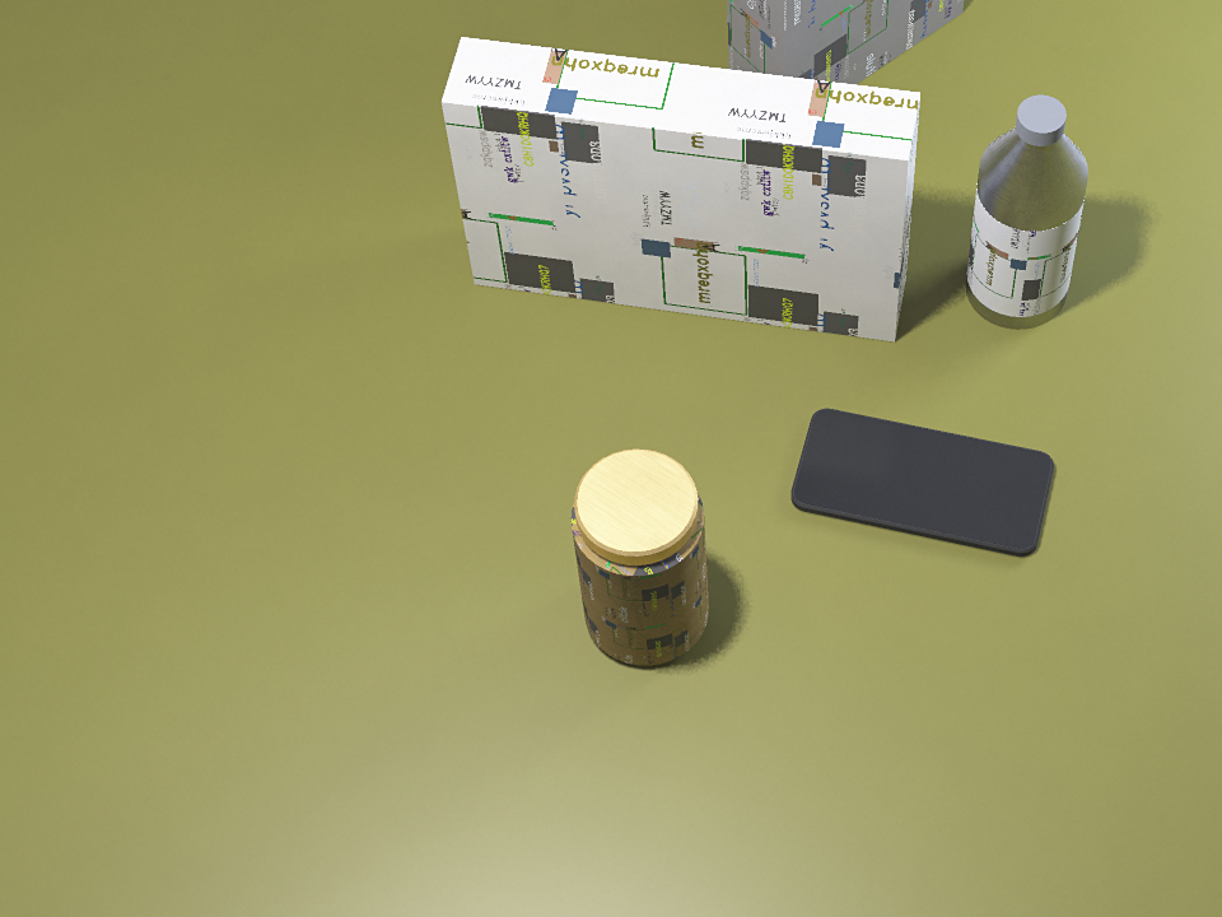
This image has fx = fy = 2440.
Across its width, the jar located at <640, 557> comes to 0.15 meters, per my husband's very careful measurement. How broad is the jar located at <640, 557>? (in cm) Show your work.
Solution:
Actual size: about 15.0 cm (as stated)
No estimate is needed, so the answer is 15.0 cm.
